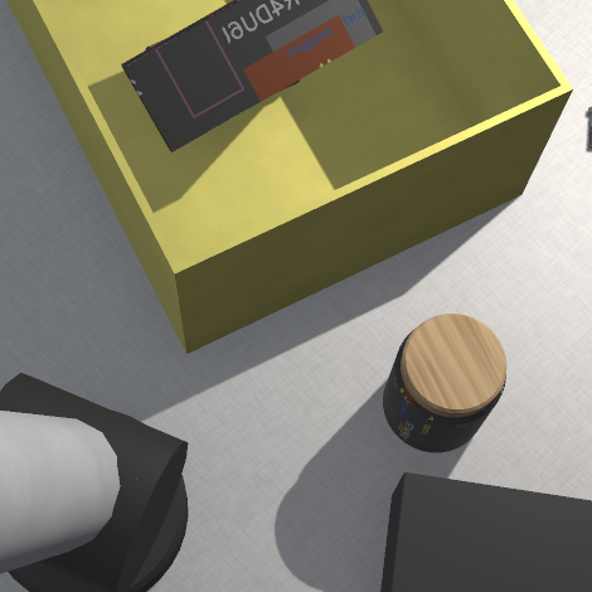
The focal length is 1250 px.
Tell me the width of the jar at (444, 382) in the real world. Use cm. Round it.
7 cm

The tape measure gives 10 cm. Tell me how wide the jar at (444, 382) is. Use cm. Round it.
10 cm

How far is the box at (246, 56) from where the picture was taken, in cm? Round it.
118 cm

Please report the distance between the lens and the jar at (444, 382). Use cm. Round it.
114 cm

